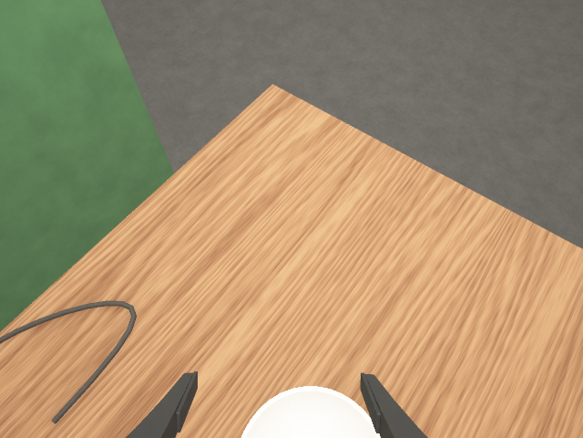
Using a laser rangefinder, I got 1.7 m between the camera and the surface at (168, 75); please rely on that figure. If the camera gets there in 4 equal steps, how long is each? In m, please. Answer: It works out to 0.425 m.
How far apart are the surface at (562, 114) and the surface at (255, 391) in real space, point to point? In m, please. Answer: The direct distance between the surface at (562, 114) and the surface at (255, 391) works out to 1.67 m.
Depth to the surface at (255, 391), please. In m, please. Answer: The surface at (255, 391) sits 0.366 m from the camera.
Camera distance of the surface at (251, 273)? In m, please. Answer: Along the camera's viewing axis, the surface at (251, 273) is 0.421 m out.
